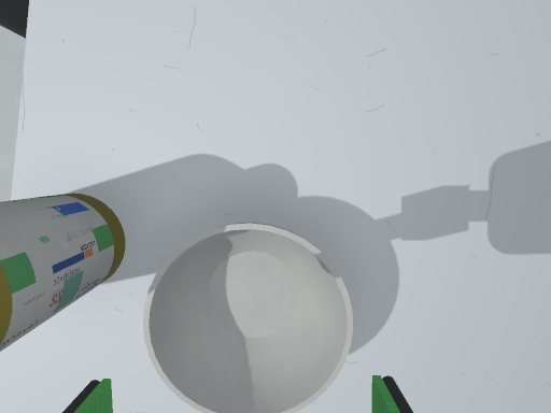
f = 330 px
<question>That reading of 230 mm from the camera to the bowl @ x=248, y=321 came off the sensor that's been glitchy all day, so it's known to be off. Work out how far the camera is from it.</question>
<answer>211 mm</answer>
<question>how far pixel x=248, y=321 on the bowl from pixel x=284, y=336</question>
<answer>25 mm</answer>
